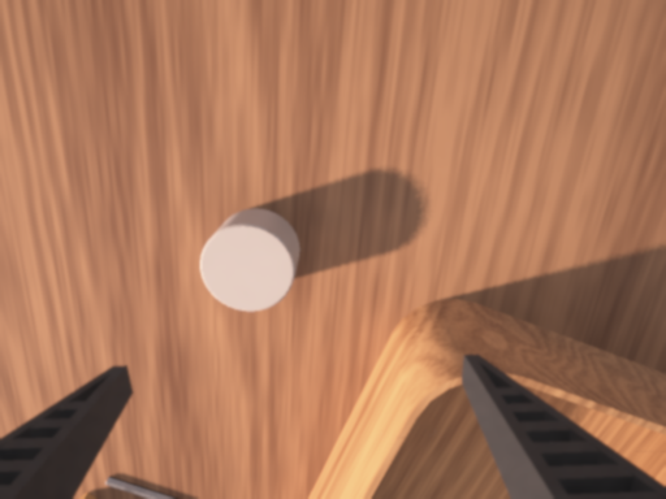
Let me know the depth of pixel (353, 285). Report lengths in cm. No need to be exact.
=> 22
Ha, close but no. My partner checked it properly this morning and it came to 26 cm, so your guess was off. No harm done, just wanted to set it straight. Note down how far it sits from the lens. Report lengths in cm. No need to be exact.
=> 26
